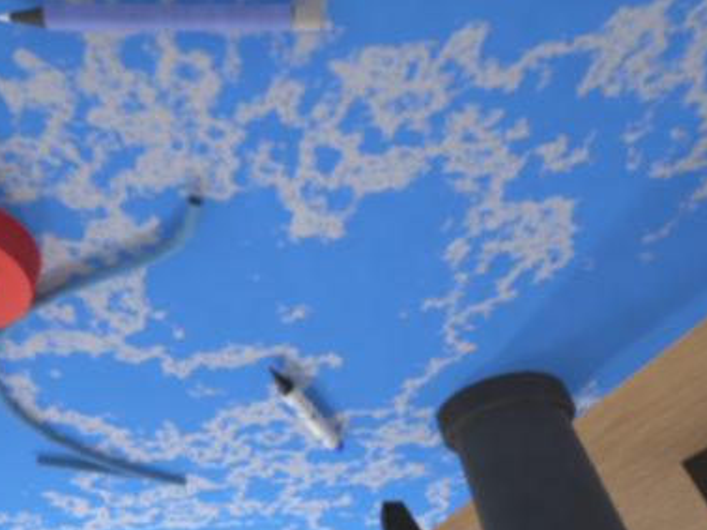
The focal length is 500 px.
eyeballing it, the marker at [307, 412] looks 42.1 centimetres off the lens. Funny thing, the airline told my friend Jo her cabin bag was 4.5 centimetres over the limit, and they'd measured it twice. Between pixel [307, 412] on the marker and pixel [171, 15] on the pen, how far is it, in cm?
24.2
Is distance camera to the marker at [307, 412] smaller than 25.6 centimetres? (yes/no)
no
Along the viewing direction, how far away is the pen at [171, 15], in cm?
14.8
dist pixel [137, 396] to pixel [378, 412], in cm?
16.5
